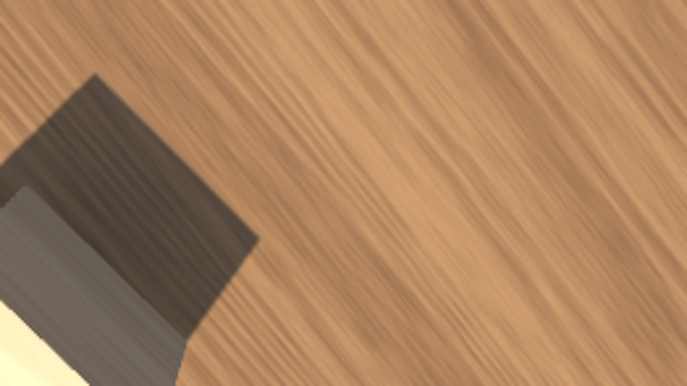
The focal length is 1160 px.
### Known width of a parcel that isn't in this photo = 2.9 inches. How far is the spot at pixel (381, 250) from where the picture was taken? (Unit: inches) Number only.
7.4

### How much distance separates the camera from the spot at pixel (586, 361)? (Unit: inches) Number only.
7.7

